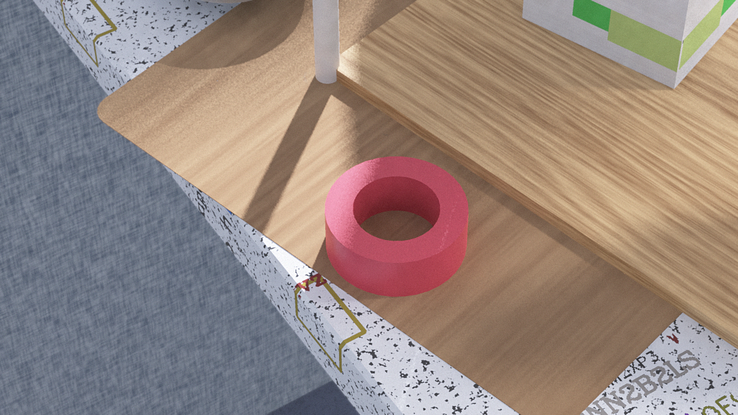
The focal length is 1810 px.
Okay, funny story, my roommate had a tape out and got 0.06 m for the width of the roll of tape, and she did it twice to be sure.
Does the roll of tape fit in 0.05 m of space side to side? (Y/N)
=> N
